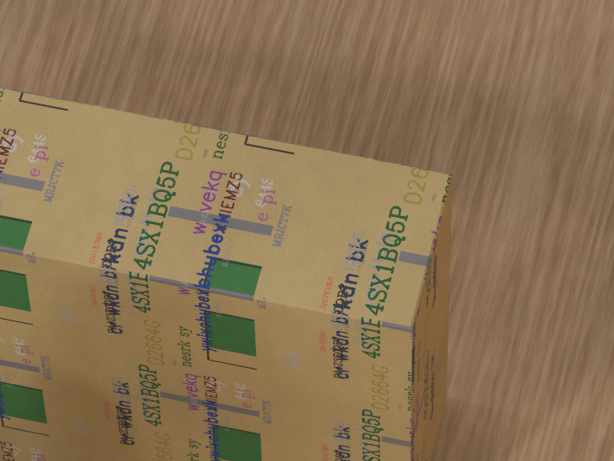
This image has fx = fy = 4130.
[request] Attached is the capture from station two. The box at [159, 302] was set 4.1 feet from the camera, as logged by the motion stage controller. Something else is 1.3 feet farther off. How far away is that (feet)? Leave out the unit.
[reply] 5.4
